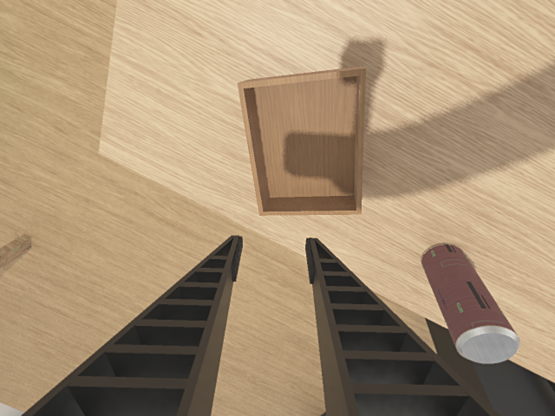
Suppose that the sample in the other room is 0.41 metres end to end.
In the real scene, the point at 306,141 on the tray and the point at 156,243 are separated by 1.39 metres, point to point.
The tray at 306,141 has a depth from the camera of 0.33 metres.
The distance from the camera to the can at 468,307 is 0.28 metres.
